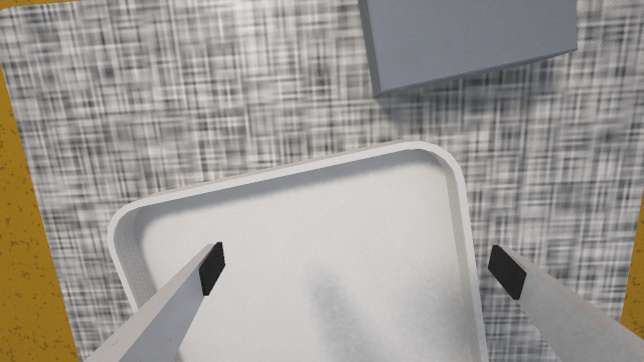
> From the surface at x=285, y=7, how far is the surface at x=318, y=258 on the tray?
Looks like 15.6 cm.
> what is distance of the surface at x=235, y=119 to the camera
Roughly 18 cm.
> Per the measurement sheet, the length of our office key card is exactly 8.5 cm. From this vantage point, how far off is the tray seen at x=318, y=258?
The tray seen at x=318, y=258 sits about 19.3 cm away.
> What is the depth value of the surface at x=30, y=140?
I'd say 18.9 cm.
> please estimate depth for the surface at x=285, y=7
About 16.5 cm.
